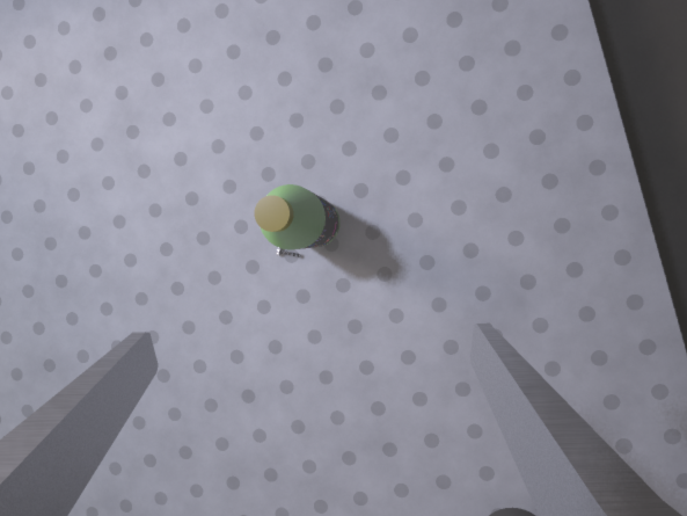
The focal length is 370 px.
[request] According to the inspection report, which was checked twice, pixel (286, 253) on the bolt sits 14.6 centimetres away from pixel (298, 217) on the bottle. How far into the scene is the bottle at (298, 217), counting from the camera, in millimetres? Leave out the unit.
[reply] 297
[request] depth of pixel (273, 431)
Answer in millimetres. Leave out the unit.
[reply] 458
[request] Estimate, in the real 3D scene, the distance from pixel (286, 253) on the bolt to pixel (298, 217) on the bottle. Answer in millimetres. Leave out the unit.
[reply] 146
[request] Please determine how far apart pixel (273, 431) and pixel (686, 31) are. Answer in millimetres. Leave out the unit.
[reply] 662
